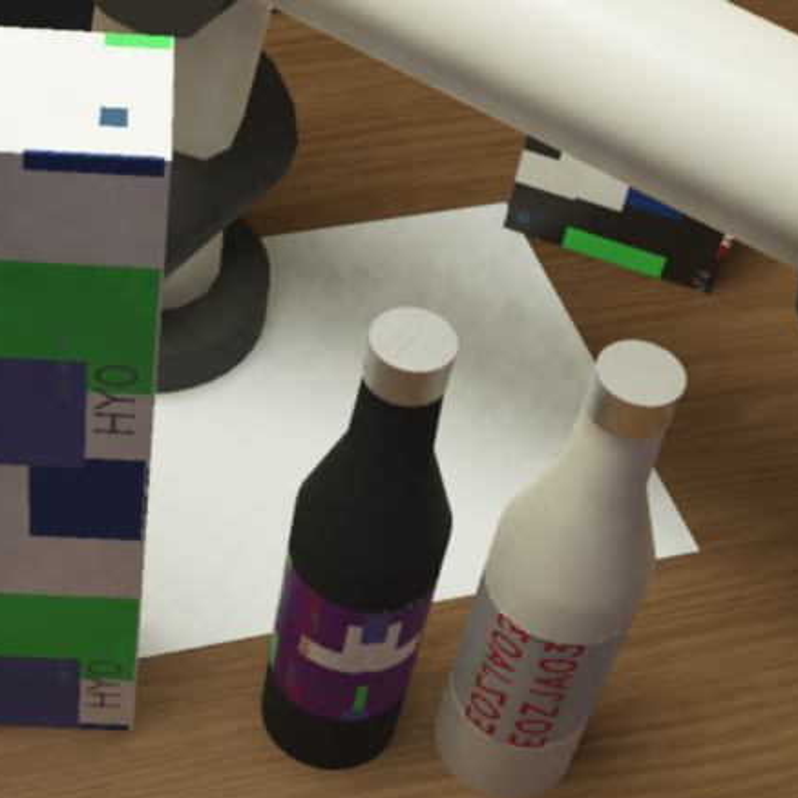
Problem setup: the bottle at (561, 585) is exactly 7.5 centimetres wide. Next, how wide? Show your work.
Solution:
True size = 7.5 cm (given)
No estimate is needed, so the answer is 7.5 cm.
